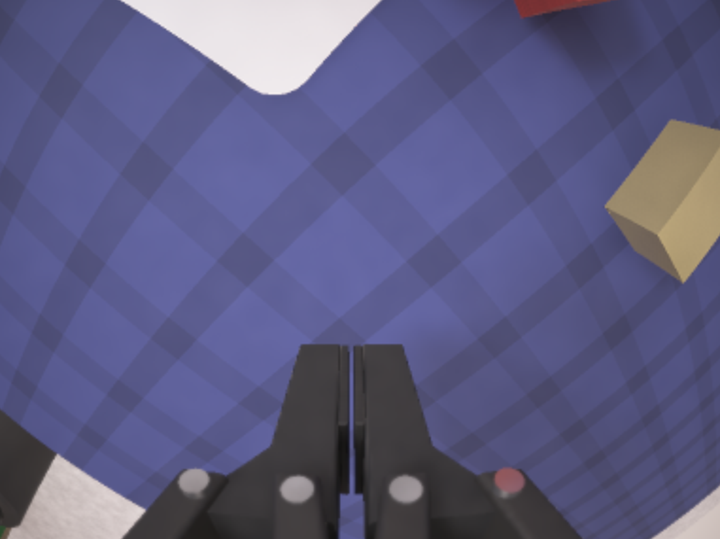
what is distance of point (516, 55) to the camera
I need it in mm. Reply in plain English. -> I'd say 113 millimeters.
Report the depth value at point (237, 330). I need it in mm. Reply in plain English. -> It's roughly 146 millimeters from the lens.
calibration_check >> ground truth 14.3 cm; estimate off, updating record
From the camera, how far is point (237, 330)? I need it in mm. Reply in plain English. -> No need to estimate: it's 143 millimeters.
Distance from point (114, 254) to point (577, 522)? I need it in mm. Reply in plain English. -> It comes to 354 millimeters.
